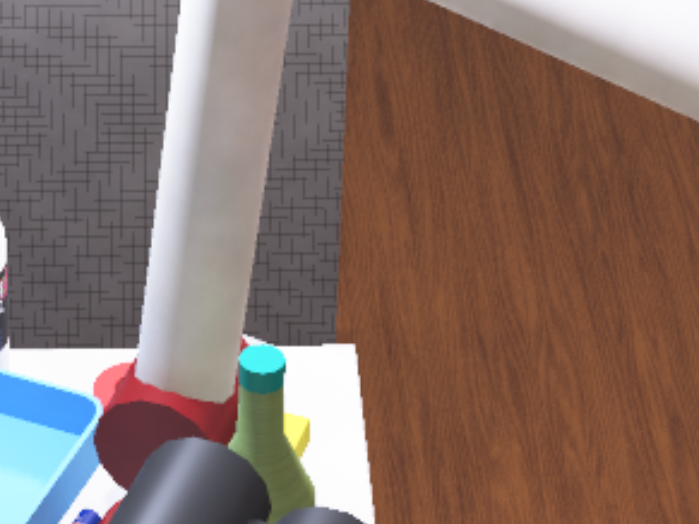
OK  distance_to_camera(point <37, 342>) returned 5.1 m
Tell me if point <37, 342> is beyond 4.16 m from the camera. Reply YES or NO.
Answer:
YES
